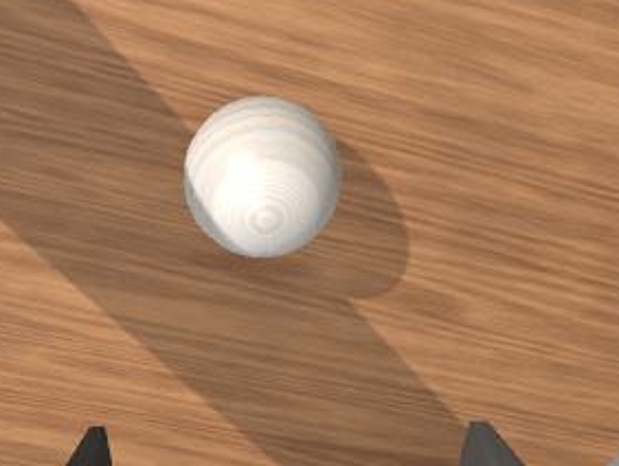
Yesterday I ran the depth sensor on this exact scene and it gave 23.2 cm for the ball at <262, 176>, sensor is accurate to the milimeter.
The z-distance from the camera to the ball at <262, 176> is 23.2 cm.
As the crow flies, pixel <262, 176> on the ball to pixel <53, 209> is 10.8 cm.
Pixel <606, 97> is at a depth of 29.1 cm.
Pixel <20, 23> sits 24.8 cm from the camera.
